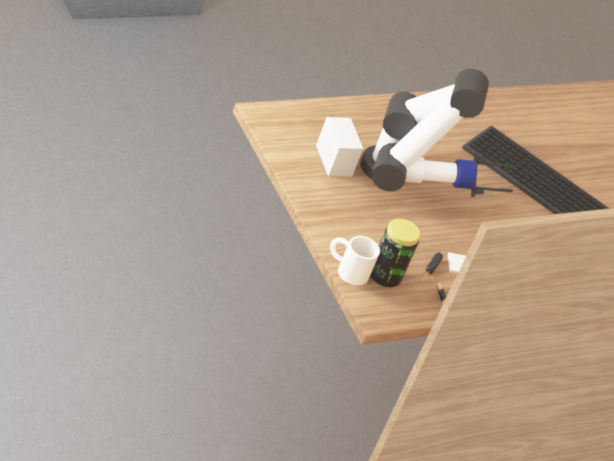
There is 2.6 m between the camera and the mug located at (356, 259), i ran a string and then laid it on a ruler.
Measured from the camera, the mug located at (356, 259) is 2.6 m away.
